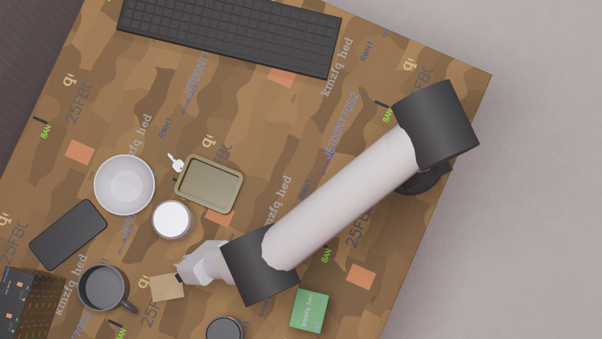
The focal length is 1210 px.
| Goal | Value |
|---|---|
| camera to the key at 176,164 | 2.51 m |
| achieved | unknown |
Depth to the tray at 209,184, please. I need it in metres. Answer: 2.4
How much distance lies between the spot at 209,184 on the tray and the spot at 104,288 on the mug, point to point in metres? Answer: 0.29
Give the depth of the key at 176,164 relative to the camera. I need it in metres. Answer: 2.41
